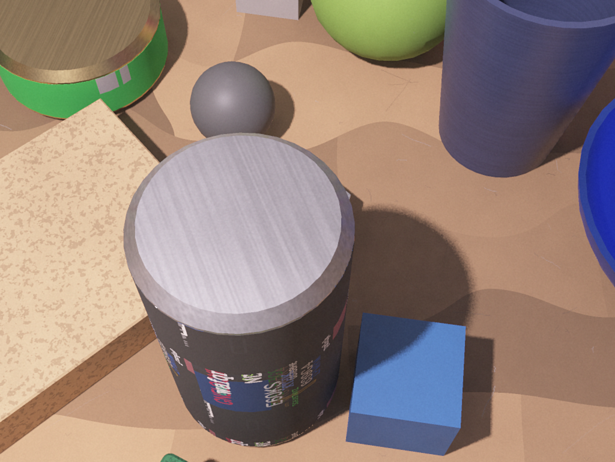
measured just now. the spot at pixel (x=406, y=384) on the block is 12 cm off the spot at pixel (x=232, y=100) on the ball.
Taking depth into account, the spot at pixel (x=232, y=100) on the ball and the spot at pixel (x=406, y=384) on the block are 12 cm apart.
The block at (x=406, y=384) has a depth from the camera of 23.4 cm.
